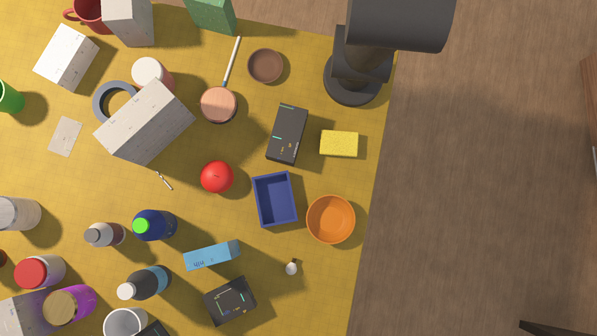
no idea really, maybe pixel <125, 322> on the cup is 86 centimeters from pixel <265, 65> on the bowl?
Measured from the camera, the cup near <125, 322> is 116 centimeters away.
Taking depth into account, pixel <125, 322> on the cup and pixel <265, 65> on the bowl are 67 centimeters apart.
